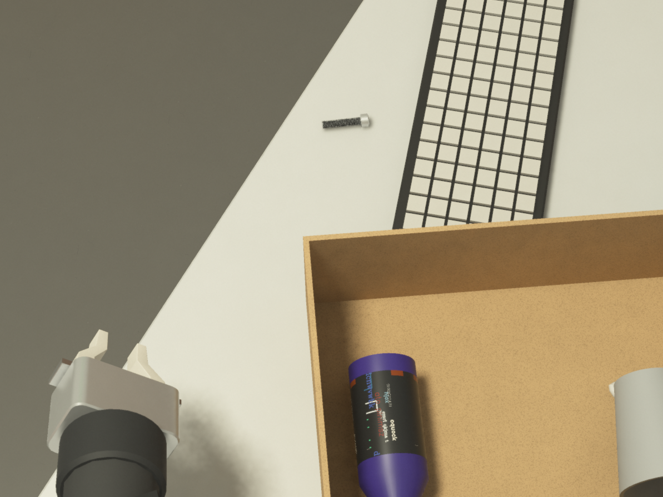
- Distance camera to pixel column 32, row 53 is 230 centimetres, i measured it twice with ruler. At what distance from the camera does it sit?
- 230 centimetres
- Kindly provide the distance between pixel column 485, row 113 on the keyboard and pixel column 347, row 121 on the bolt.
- 12.7 centimetres
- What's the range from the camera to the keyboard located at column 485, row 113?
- 129.5 centimetres
